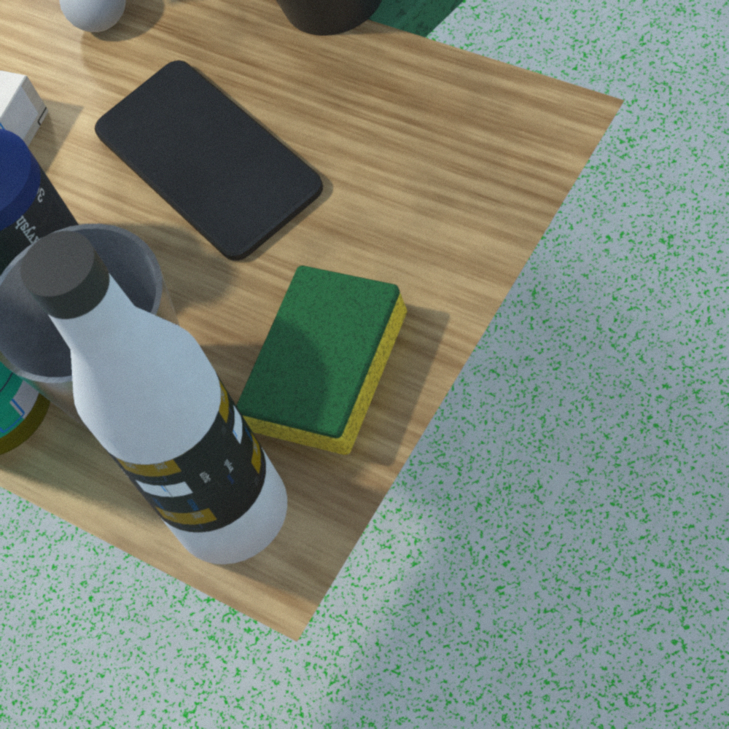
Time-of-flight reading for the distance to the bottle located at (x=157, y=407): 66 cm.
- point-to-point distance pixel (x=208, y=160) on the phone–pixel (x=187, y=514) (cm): 25.5
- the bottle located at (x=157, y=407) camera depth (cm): 66
